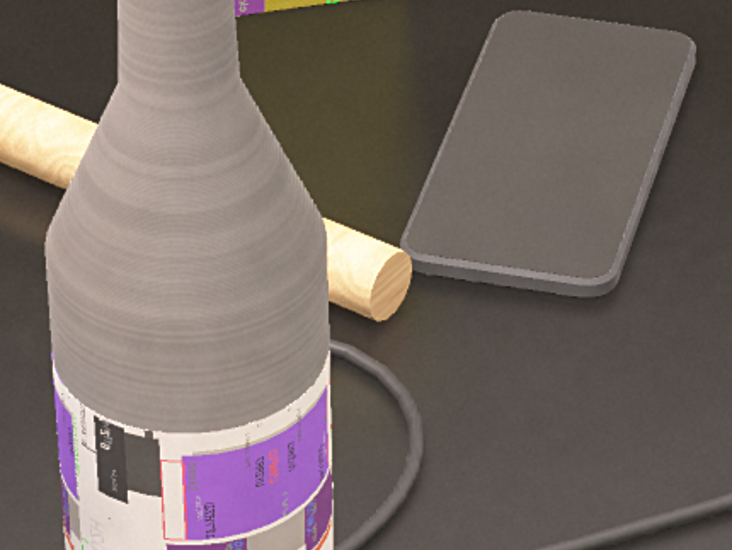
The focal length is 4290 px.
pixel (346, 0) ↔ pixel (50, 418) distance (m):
0.259
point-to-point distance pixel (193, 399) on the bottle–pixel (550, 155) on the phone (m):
0.374
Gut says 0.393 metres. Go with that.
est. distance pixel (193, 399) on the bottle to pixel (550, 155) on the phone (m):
0.374
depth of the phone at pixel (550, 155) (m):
1.49
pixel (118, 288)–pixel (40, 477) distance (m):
0.251
